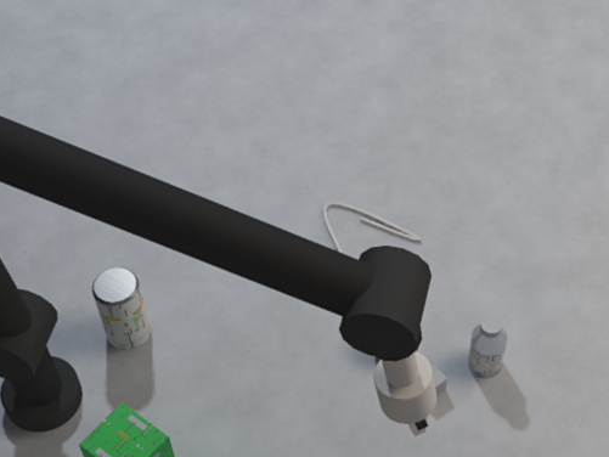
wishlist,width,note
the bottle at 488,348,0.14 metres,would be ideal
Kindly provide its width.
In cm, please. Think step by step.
Distance from the camera ~ 162.4 cm
Edge pixels: (471, 343), (504, 349)
Size in pixels = sqrt((504 - 471)**2 + (349 - 343)**2) = 34 px
Focal length ~ 1170 px
True size = distance from the camera * size in pixels / focal length = 162.4 * 34 / 1170 = 4.7 cm
